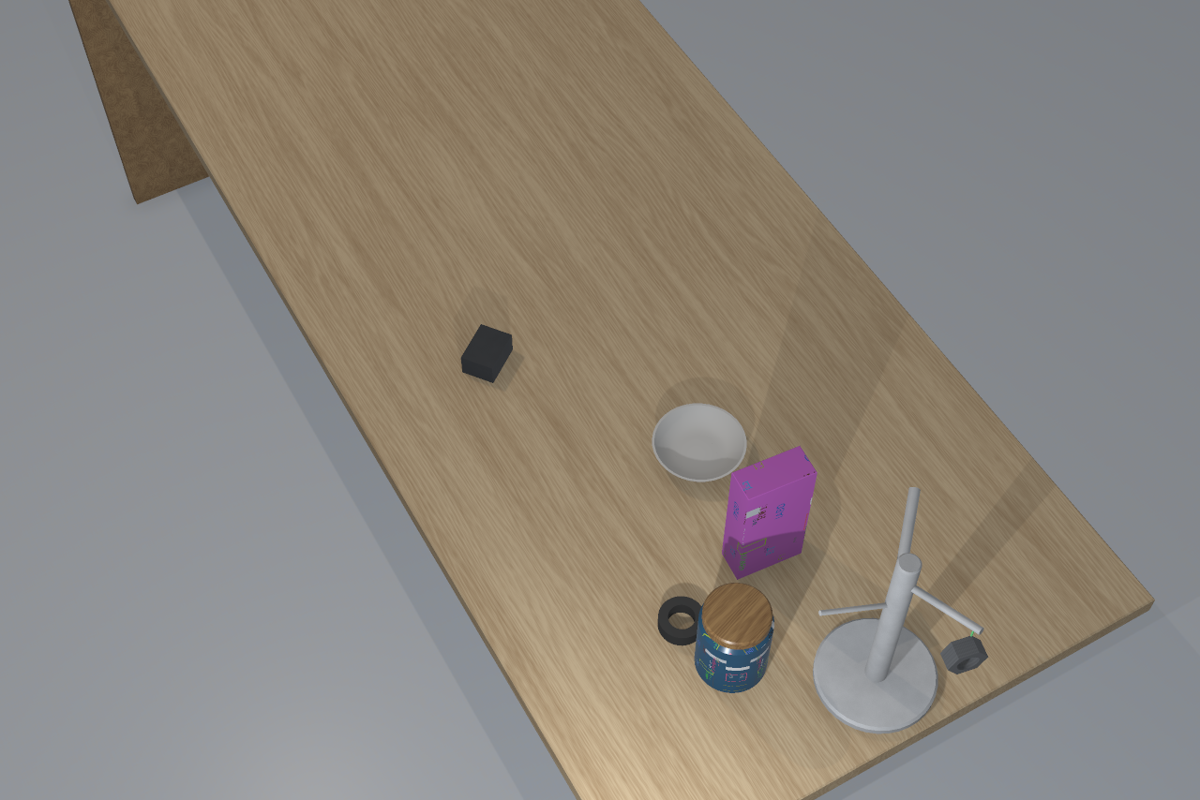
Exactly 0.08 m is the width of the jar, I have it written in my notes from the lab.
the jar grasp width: 0.08 m
